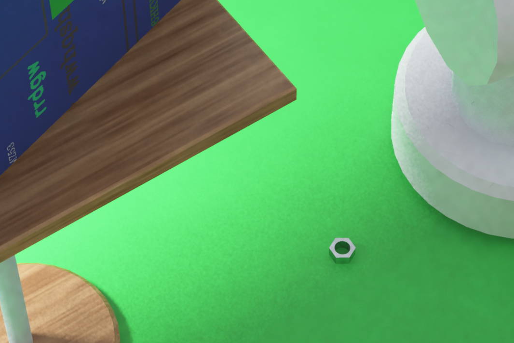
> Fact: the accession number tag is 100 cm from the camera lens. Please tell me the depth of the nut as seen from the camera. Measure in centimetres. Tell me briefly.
Seen from the camera, the nut lies at a depth of 74.3 cm.
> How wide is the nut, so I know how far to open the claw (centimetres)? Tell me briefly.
The nut measures 1.1 cm across.
